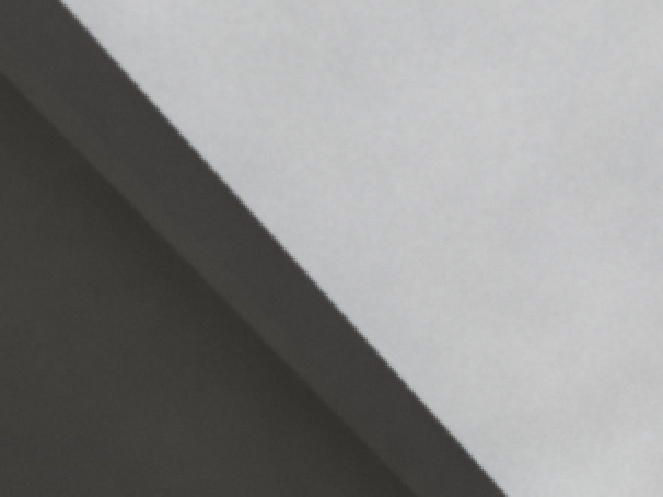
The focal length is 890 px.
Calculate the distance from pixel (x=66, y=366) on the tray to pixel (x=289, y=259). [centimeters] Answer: Looks like 3 cm.
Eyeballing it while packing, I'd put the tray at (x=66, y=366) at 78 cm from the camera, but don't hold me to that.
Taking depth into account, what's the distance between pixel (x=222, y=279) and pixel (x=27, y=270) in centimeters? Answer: Just about 2.6 cm.
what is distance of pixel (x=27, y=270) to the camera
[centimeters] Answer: 10.1 cm, roughly.
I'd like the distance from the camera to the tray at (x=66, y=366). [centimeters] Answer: Looks like 10.8 cm.
